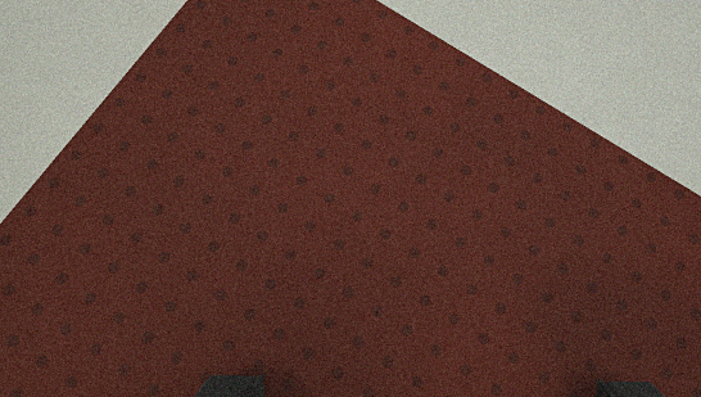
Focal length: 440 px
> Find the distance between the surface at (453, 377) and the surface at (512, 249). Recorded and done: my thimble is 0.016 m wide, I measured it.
0.04 m
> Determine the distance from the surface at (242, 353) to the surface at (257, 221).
0.037 m
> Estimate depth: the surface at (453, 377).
0.118 m
